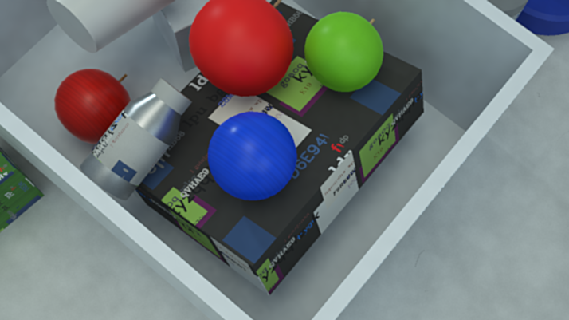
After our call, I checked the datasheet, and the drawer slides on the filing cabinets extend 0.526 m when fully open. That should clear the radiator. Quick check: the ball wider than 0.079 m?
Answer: no
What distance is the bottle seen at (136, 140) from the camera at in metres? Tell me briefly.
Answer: 0.528 m or so.
